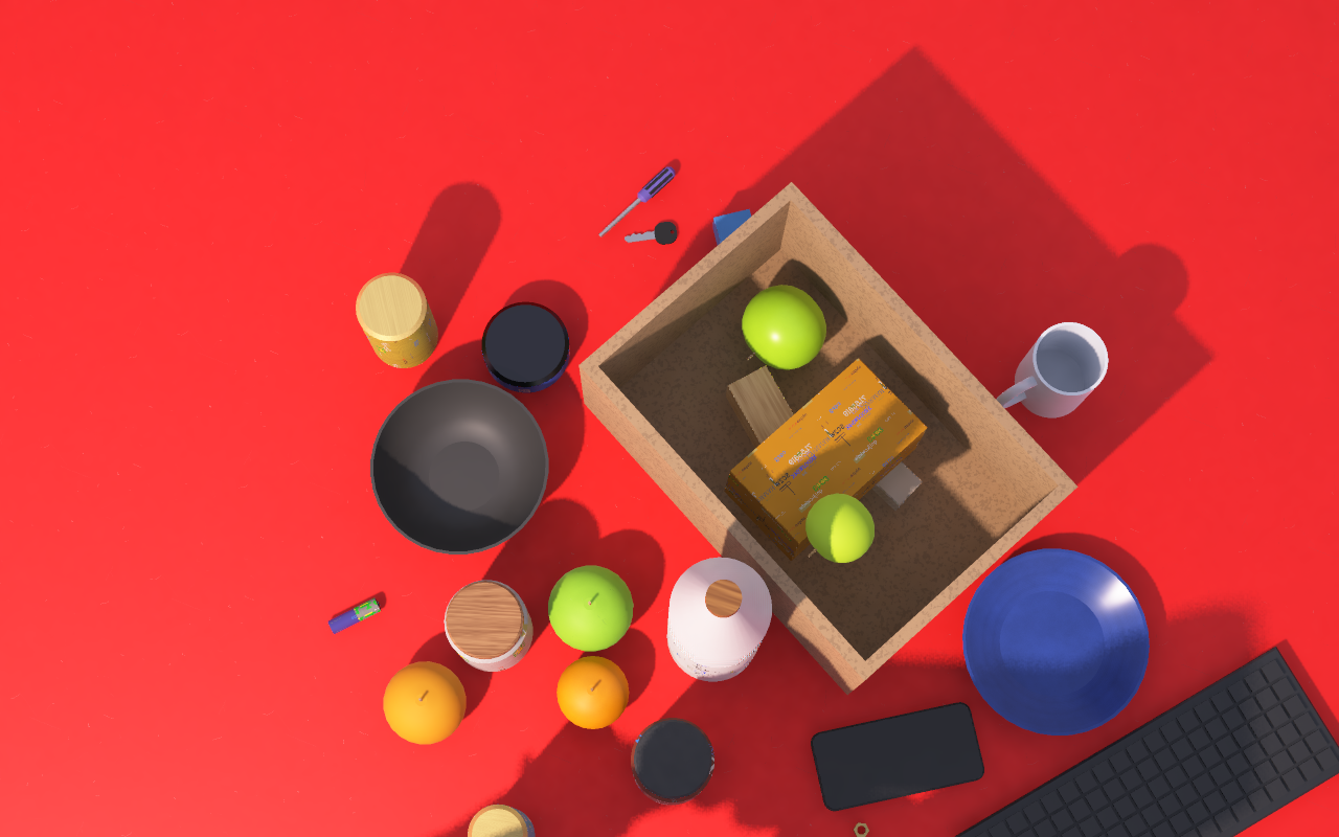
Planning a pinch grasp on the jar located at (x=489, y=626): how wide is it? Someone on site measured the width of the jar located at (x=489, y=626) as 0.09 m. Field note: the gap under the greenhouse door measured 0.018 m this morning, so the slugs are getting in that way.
0.09 m
